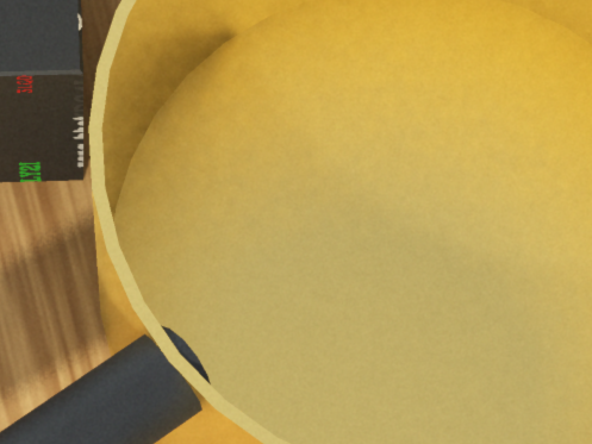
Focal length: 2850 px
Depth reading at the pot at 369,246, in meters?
About 0.739 metres
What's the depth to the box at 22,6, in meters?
About 0.678 metres
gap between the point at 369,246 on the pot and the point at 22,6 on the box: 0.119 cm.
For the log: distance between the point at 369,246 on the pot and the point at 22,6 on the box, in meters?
I think there's been a mix-up: it looks like 0.119 metres, not 0.119 cm.
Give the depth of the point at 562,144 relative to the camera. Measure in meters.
About 0.752 metres
